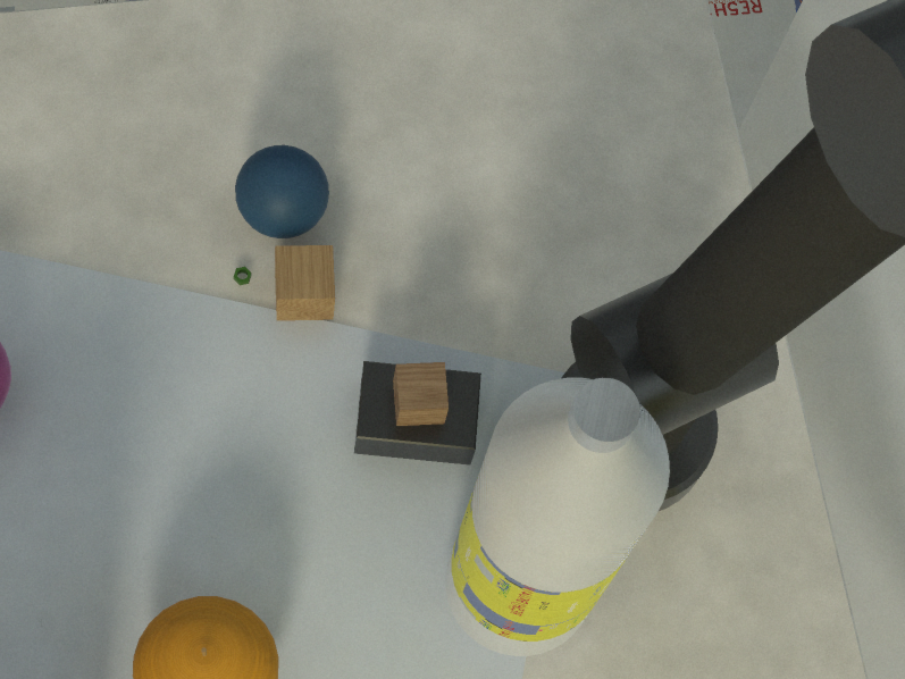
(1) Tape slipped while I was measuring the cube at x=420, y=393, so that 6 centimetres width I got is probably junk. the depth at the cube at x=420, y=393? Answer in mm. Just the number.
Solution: 1114
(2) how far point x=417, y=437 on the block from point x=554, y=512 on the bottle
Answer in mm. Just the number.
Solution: 250
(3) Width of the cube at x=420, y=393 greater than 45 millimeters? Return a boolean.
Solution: False
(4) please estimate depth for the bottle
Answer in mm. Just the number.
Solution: 899
